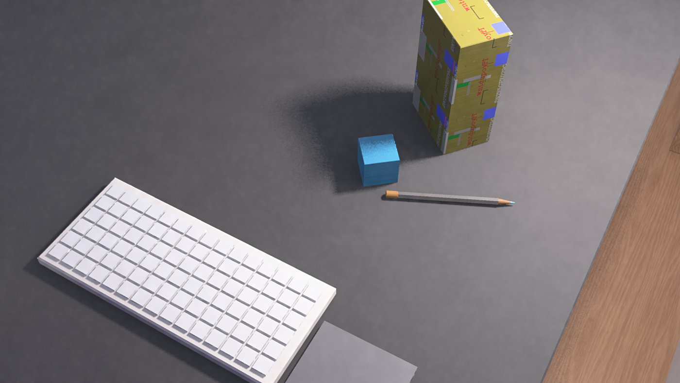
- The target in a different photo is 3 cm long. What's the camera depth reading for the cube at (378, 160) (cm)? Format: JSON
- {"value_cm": 89.2}
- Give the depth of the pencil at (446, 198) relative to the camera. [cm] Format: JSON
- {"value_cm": 90.1}
